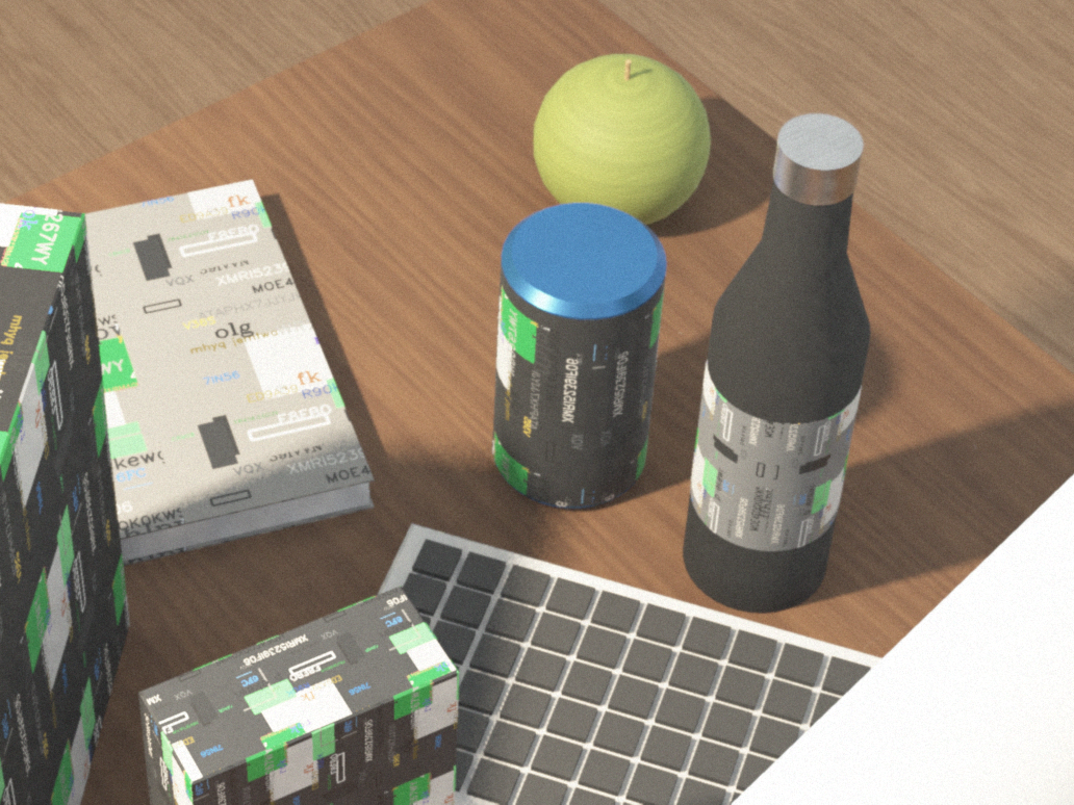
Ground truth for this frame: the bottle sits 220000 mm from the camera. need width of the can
65 mm

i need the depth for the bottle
It looks closer to 1001 mm, so I'd double-check that 220000 mm.

